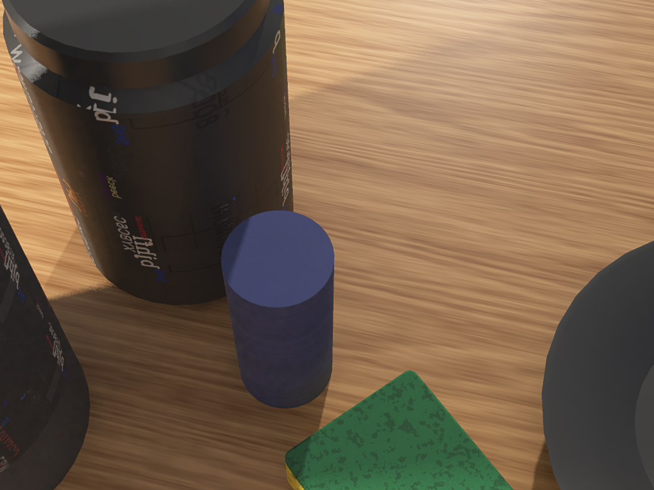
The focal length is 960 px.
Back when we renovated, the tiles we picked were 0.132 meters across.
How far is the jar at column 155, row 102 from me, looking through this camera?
0.283 meters

